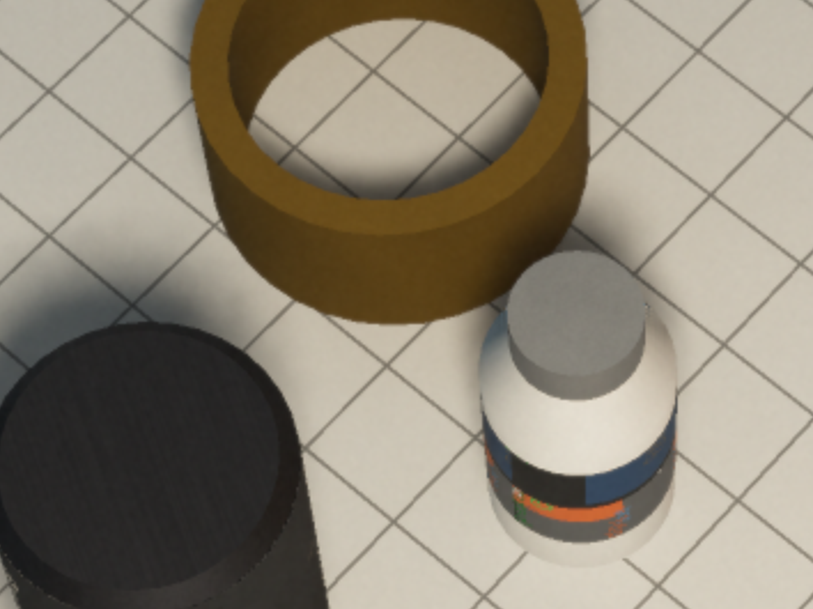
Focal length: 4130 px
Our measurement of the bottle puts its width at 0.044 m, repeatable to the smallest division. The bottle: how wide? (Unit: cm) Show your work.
Actual size ≈ 4.4 cm (as stated)
No estimate is needed, so the answer is 4.4 cm.
